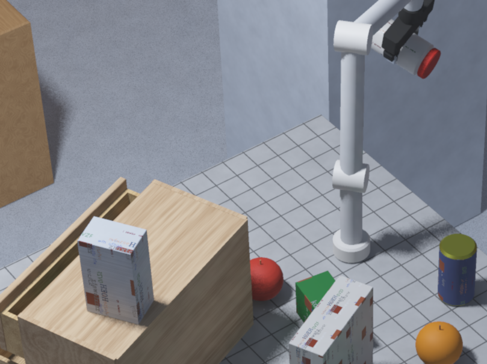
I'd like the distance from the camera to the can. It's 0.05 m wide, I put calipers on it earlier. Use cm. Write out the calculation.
Actual size ≈ 5.0 cm (your figure)
Edge pixels: (438, 269), (475, 270)
Apparent size = √((475 − 438)² + (270 − 269)²) = 37 px
Focal length ≈ 1930 px
Distance from the camera = focal length × actual size / apparent size = 1930 × 5.0 / 37 = 260.8 cm
